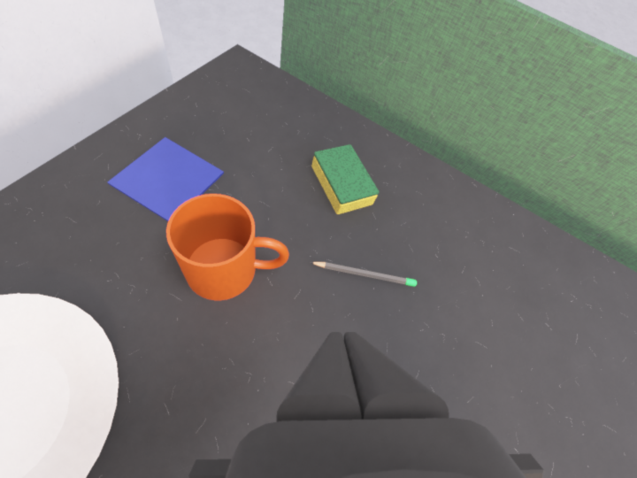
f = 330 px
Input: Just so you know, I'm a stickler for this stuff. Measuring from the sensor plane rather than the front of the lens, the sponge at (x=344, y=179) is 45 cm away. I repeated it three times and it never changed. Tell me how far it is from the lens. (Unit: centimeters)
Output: 45 cm
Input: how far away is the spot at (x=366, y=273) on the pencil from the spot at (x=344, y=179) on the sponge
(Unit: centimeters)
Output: 13.3 cm
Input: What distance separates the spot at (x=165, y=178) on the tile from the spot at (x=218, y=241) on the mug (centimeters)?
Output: 11.9 cm
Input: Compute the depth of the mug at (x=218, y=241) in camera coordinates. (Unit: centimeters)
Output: 40.4 cm
